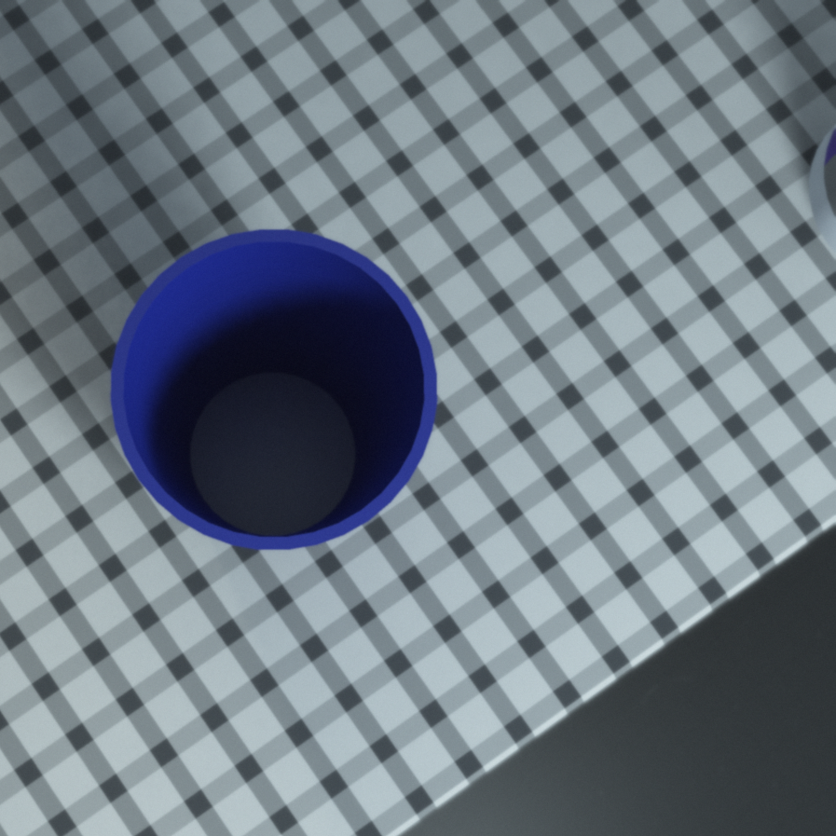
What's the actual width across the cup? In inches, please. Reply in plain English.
The true width of the cup is 2.9 inches.
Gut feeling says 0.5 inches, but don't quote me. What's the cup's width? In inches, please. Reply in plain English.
Width-wise, the cup comes in at 2.9 inches.
